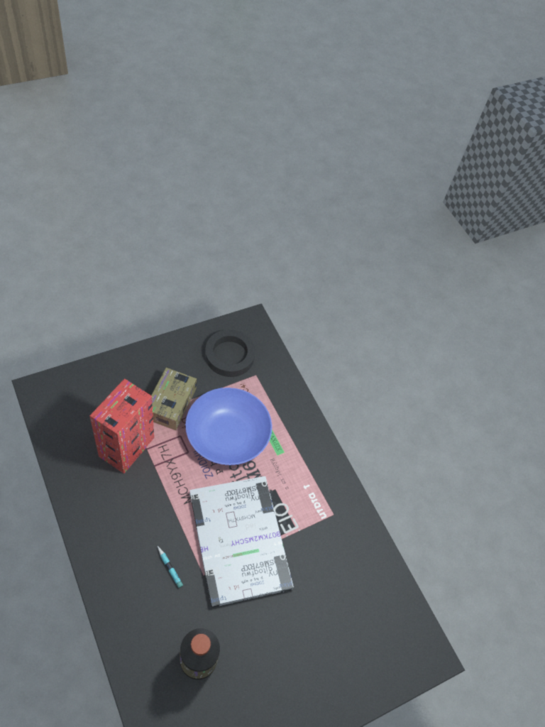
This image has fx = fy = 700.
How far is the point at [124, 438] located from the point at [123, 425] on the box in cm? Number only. 4.1
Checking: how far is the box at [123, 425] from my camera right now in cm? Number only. 124.9
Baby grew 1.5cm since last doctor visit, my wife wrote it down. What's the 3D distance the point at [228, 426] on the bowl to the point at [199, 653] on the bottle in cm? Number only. 49
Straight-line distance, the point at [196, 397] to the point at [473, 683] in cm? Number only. 110.1
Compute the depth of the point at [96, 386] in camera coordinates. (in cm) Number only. 148.3
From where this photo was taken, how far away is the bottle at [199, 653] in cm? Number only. 109.5
